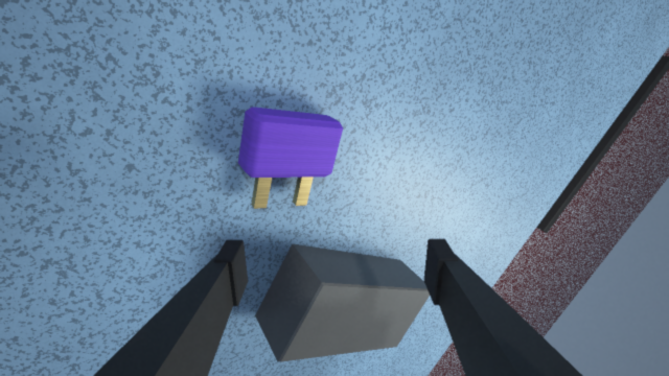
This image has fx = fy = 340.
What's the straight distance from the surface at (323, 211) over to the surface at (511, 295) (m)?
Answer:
2.818 metres
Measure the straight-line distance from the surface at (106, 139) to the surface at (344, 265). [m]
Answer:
0.134 metres
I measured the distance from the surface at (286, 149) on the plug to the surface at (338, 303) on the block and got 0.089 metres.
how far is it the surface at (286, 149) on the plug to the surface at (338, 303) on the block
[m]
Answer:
0.089 metres
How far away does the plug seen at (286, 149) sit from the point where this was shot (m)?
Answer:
0.147 metres
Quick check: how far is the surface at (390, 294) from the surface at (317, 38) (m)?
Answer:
0.148 metres
